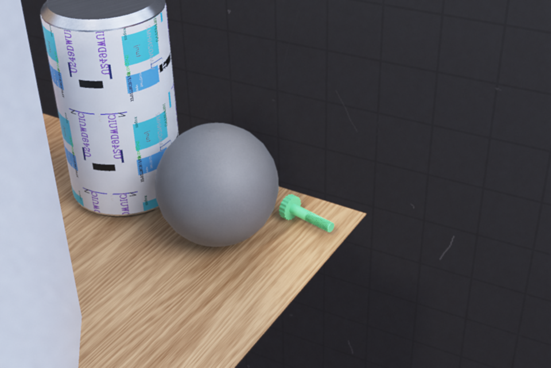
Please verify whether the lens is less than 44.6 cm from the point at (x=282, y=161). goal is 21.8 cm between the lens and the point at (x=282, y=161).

nope

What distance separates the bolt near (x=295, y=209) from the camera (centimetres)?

48.6

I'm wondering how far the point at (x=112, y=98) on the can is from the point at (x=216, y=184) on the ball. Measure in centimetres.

7.5

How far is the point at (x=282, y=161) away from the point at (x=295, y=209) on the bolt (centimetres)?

21.6

